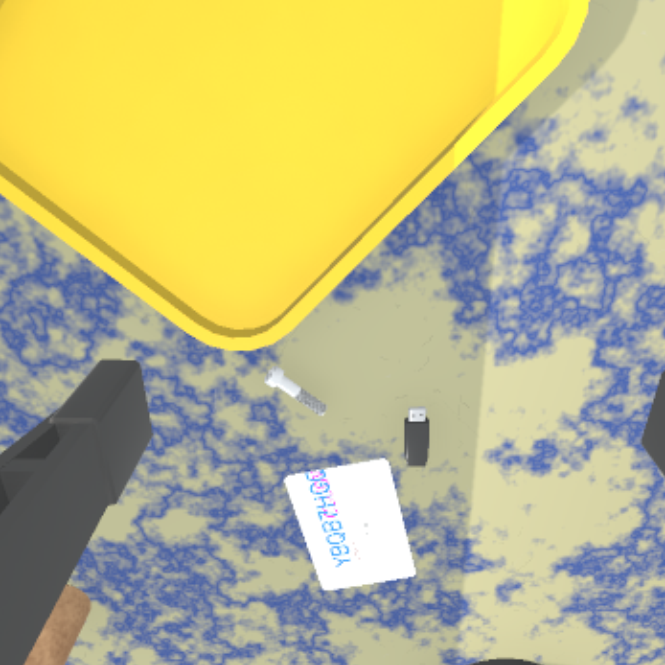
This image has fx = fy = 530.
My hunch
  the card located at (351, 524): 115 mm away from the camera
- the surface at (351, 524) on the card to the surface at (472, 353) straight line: 117 mm
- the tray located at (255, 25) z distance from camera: 182 mm
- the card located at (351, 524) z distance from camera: 291 mm
